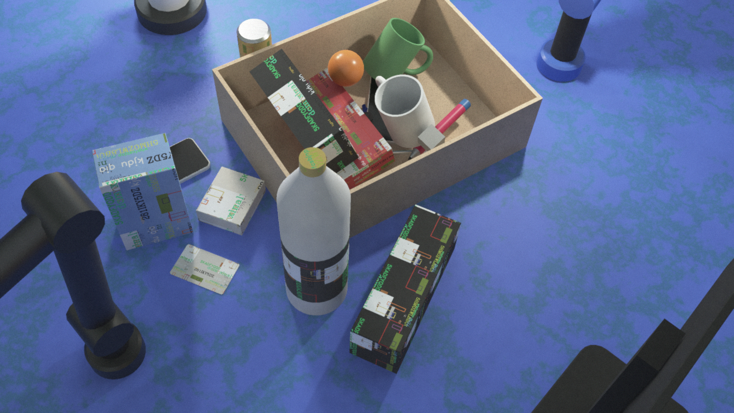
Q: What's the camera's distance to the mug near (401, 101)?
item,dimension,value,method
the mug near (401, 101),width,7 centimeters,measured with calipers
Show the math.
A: Real span ≈ 7.0 cm (given)
Edges: (382, 117), (426, 100)
Apparent span = √((426 - 382)² + (117 - 100)²) = 47 px
Focal length ≈ 790 px
Depth = focal length · real span / apparent span = 790 · 7.0 / 47 = 117.7 cm
